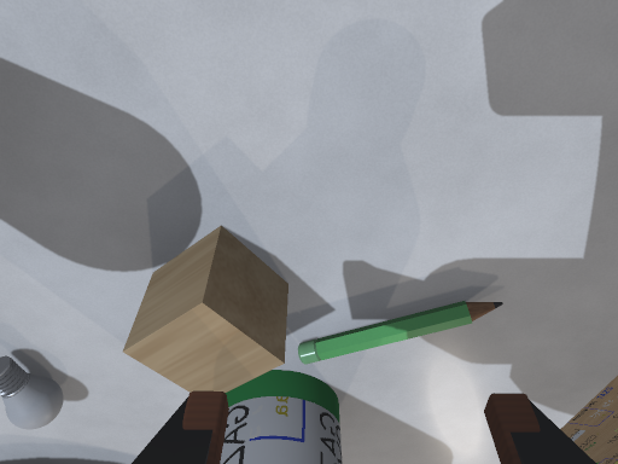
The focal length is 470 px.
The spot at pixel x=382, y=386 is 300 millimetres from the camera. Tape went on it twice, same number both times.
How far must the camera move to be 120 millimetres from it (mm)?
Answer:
180 millimetres
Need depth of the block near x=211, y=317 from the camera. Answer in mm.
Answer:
186 millimetres
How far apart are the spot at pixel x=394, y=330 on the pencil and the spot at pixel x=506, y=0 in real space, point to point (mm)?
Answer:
162 millimetres
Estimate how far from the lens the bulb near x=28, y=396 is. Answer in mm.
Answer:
271 millimetres
